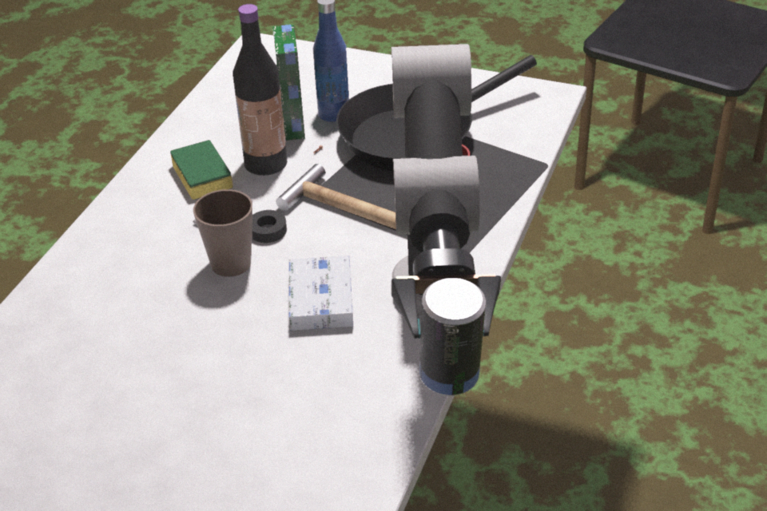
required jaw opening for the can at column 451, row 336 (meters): 0.06
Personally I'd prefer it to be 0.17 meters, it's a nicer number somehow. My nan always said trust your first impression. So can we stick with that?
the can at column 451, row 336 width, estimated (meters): 0.06
